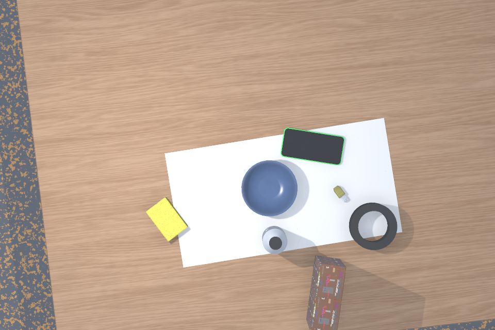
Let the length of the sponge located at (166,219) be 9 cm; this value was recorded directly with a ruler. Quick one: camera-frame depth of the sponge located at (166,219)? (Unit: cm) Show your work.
True size = 9.0 cm (from the question)
Opposite edges: (155, 204), (178, 233)
Apparent size = sqrt((178 - 155)^2 + (233 - 204)^2) = 37 px
Focal length ≈ 1260 px
Depth = focal length * true size / apparent size = 1260 * 9.0 / 37 = 306.5 cm
